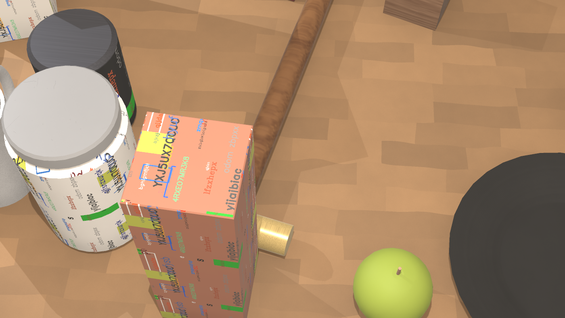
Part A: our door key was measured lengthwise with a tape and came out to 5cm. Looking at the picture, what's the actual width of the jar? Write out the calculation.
Depth ~ 54.5 cm
Opposite edges: (28, 188), (131, 128)
Size in pixels = sqrt((131 - 28)**2 + (188 - 128)**2) = 119 px
Focal length ~ 740 px
Real size = depth * size in pixels / focal length = 54.5 * 119 / 740 = 8.8 cm
